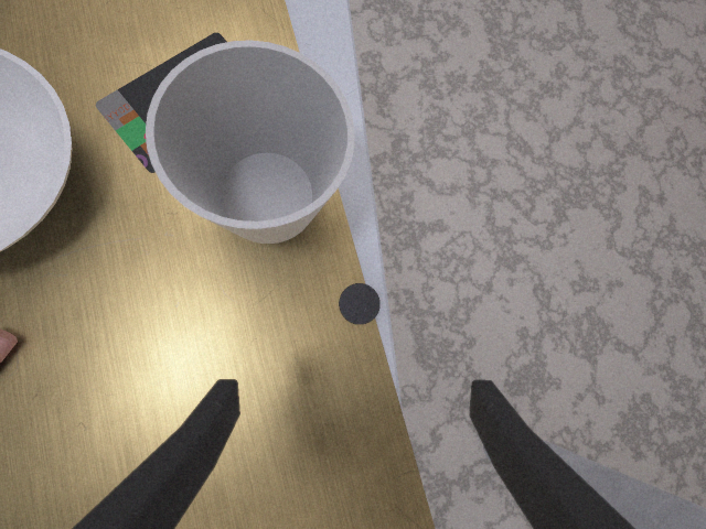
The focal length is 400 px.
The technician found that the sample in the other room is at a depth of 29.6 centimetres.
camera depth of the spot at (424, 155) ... 99.6 centimetres
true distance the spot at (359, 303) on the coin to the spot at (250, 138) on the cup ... 10.9 centimetres
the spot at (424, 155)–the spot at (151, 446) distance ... 92 centimetres
